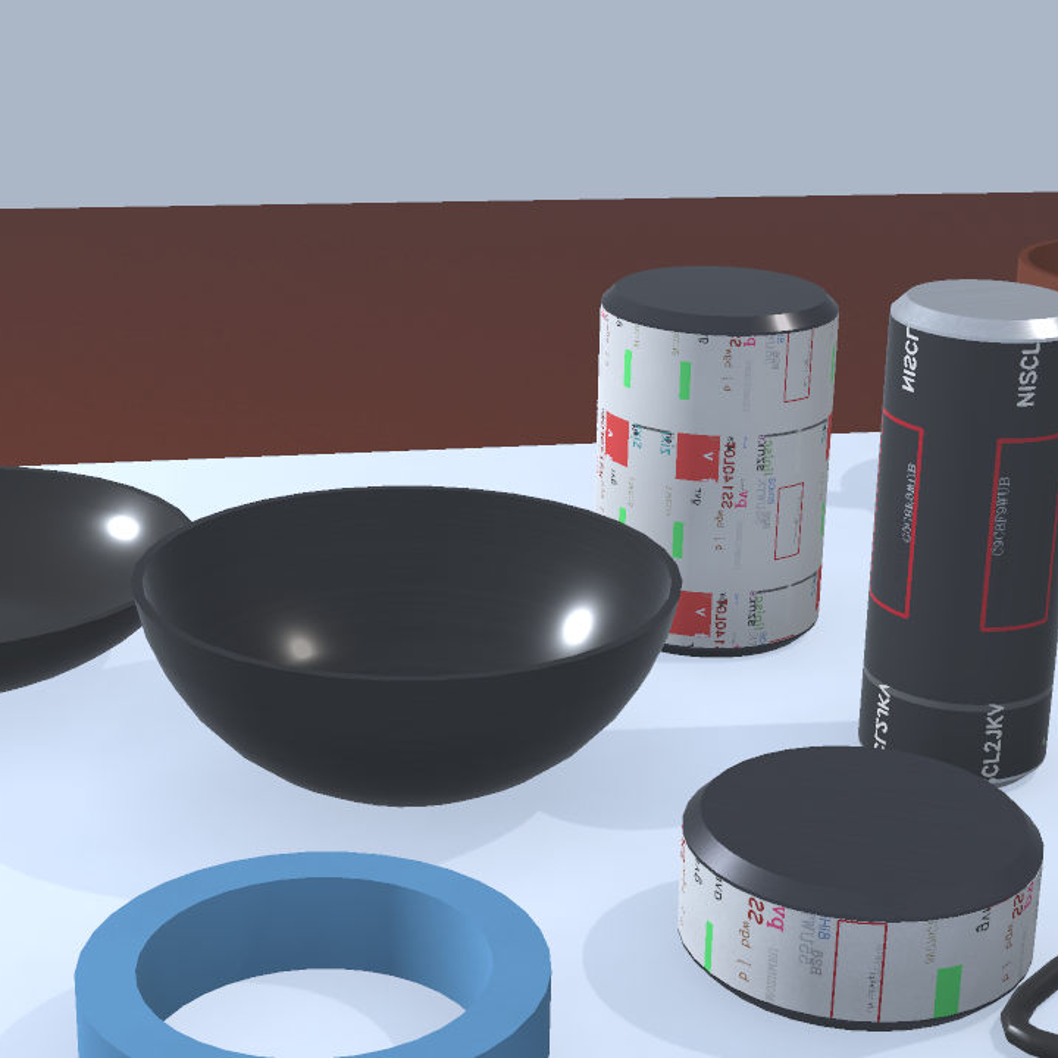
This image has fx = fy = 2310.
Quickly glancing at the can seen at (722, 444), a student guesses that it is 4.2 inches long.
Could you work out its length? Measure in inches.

4.9

